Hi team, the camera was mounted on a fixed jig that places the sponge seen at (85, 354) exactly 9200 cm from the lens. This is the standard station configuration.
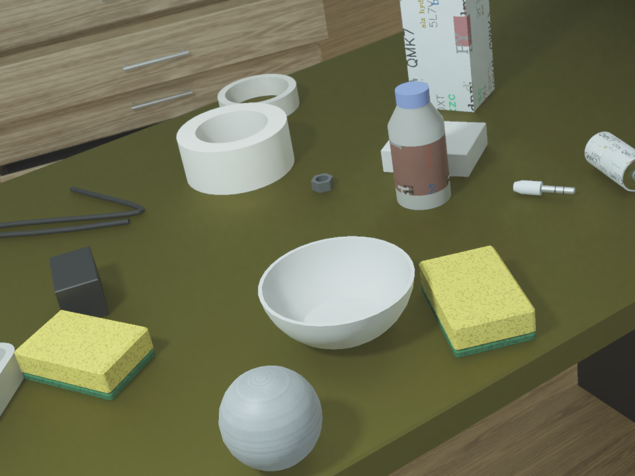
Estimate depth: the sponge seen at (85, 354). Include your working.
9200 cm can't be right, so I'll go by the picture.
Real size: about 9.5 cm
Edges: (26, 341), (142, 367)
Size in pixels = sqrt((142 - 26)^2 + (367 - 341)^2) = 119 px
Focal length: about 970 px
Distance from the camera = focal length * real size / size in pixels = 970 * 9.5 / 119 = 77.4 cm
